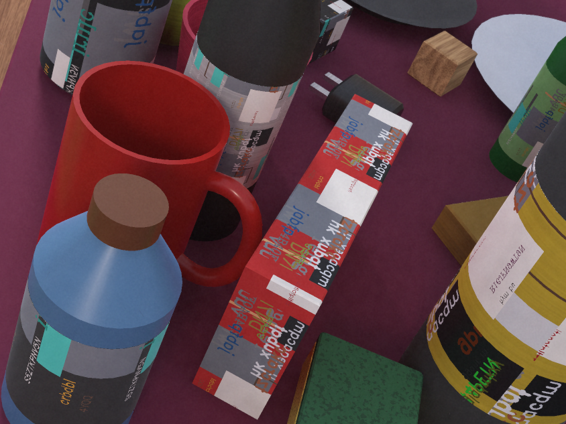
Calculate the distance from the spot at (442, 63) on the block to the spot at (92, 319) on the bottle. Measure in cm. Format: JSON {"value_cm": 46.2}
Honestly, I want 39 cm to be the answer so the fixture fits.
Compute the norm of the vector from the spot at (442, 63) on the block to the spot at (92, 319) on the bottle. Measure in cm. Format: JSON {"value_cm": 46.2}
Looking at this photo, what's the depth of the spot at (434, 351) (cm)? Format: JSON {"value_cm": 50.3}
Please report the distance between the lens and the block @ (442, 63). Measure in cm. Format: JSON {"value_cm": 76.3}
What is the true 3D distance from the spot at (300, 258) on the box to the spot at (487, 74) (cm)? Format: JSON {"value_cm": 40.4}
